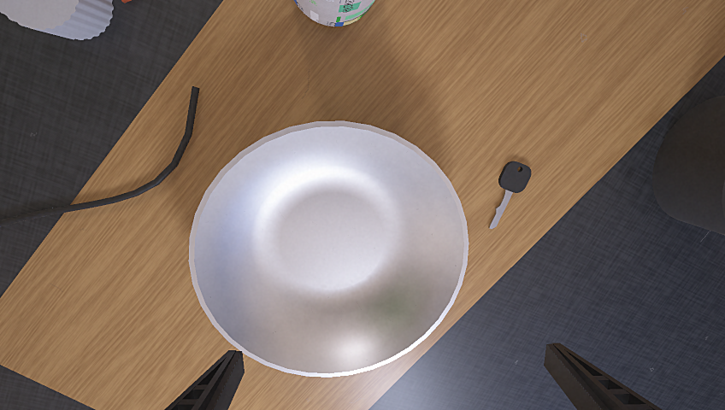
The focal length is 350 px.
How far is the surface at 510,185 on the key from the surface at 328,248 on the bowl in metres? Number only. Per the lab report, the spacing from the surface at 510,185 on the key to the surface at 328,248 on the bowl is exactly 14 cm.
0.14

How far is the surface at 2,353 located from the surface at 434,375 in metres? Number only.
0.322

